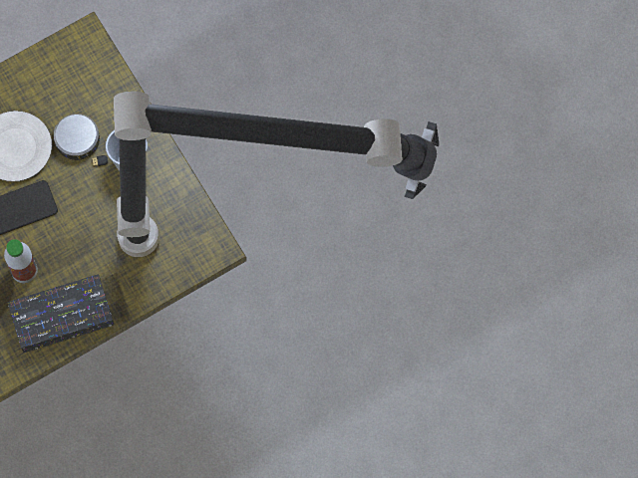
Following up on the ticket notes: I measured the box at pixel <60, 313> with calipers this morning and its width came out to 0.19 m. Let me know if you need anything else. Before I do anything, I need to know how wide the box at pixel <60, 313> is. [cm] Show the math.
Physical size = 19.0 cm (your figure)
There's nothing to calculate: the width is 19.0 cm.
